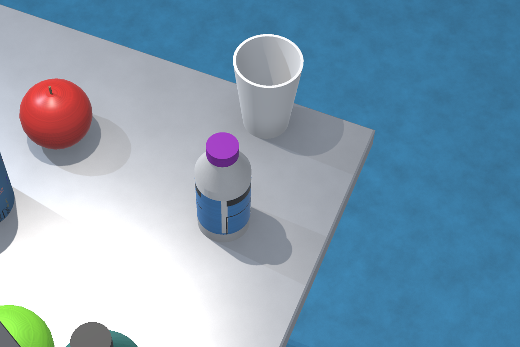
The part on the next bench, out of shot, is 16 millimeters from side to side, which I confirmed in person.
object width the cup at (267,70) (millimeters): 64
